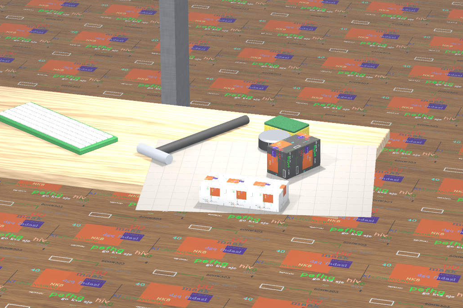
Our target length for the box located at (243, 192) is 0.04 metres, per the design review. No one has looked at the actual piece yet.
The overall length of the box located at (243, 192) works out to 0.22 metres.
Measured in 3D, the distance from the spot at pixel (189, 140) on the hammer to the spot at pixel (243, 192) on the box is 0.41 metres.
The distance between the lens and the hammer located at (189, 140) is 5.52 metres.
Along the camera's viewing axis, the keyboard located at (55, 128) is 5.6 metres out.
